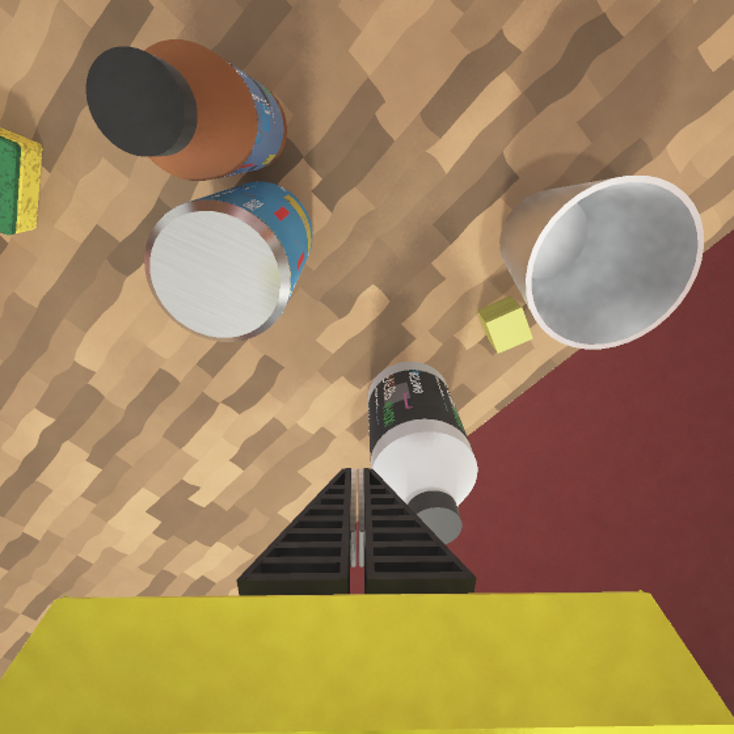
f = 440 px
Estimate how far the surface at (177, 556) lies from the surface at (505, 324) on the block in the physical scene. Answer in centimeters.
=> 39.2 cm
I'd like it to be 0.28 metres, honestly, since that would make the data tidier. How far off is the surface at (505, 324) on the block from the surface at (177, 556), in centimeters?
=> 39.2 cm
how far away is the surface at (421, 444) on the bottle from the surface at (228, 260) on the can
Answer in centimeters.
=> 15 cm
